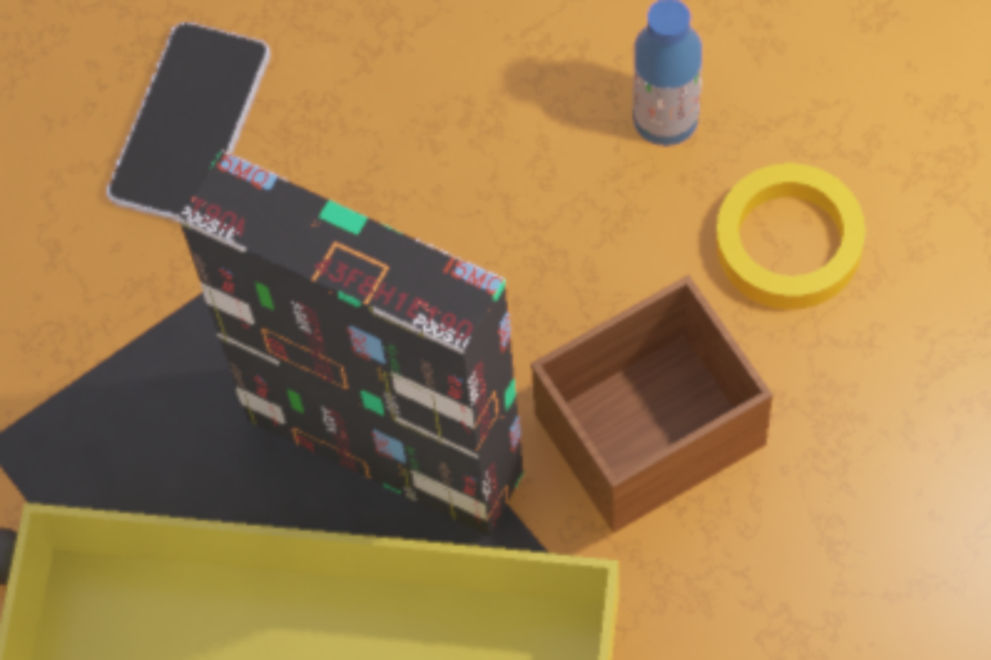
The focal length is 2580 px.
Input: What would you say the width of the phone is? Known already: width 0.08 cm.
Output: 0.08 cm can't be right. It looks like about 0.08 metres.
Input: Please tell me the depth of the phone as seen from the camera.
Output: That's 1.9 metres.
